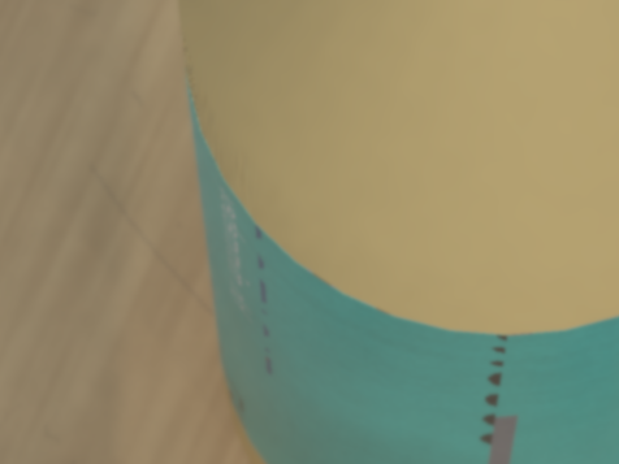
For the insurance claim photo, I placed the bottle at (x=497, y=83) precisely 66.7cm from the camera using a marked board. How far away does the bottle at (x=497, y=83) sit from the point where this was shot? Using the given value, 66.7cm.
